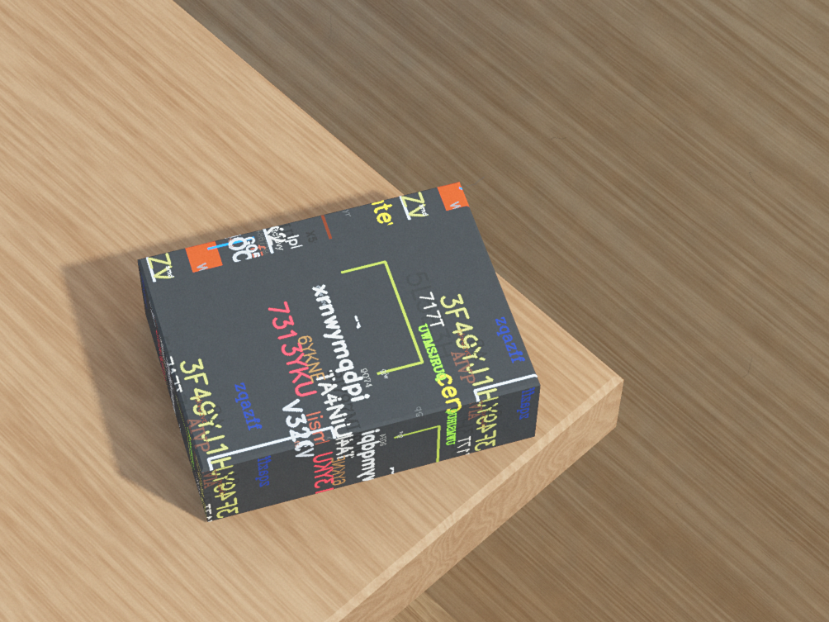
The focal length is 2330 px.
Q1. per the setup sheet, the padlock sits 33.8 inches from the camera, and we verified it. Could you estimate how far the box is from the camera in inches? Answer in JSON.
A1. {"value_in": 25}

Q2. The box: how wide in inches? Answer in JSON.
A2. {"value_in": 3.8}

